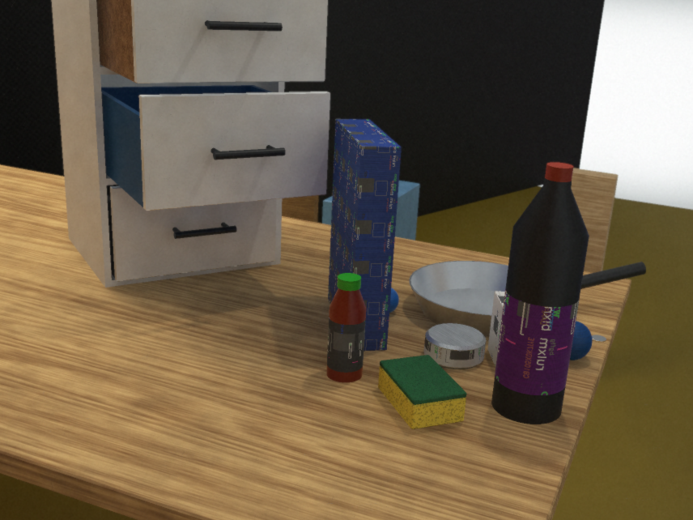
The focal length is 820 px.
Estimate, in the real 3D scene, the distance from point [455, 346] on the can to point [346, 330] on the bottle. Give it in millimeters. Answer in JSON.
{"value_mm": 162}

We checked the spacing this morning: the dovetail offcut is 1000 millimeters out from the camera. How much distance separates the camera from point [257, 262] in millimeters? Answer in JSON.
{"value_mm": 1449}

